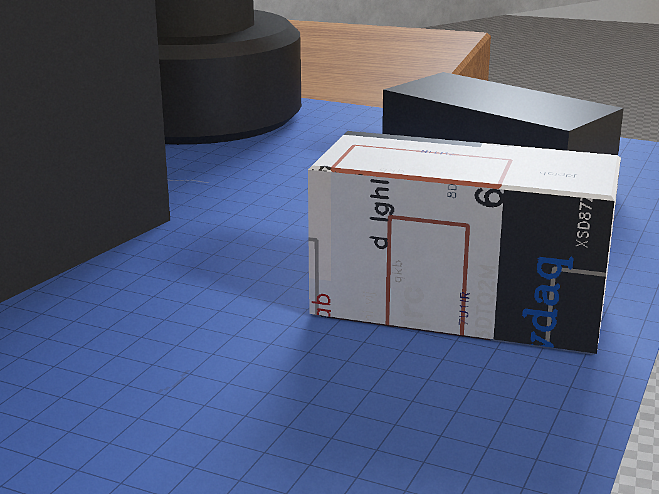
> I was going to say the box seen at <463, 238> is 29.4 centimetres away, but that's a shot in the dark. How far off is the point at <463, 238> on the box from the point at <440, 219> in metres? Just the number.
0.006
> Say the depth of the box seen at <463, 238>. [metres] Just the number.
0.216
